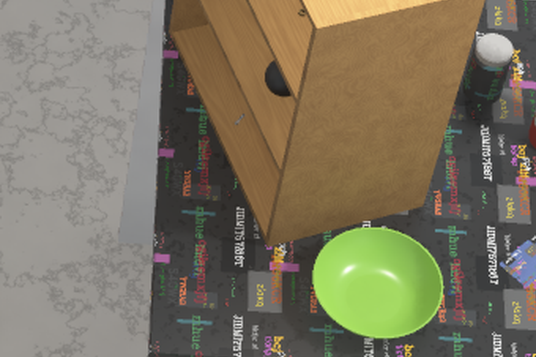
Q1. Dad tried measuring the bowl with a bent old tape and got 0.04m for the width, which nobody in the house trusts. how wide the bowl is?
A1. Approx. 0.18m.

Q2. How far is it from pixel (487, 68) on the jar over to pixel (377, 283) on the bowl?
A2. Approx. 0.39m.

